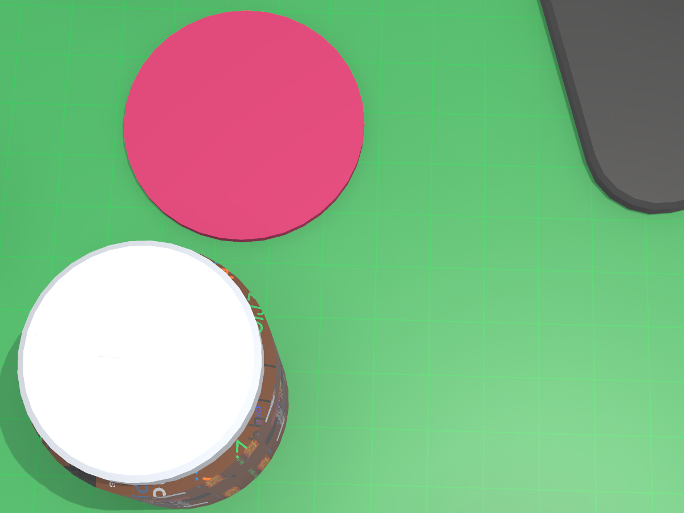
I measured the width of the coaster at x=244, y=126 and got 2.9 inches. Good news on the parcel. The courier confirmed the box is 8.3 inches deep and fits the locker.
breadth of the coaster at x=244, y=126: 2.9 inches
